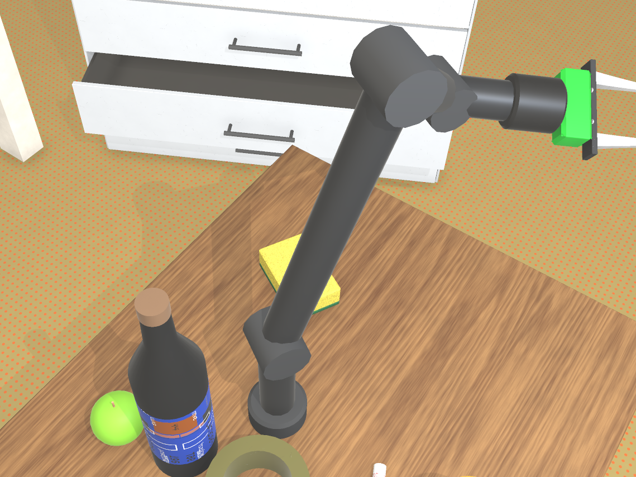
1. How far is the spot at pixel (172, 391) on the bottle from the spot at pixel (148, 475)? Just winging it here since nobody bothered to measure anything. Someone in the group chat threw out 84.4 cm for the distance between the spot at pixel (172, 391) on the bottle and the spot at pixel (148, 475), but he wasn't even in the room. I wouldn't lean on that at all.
20.3 cm
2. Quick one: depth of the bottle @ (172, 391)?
74.4 cm
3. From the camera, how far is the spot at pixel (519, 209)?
206.4 cm
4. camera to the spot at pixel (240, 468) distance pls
88.9 cm
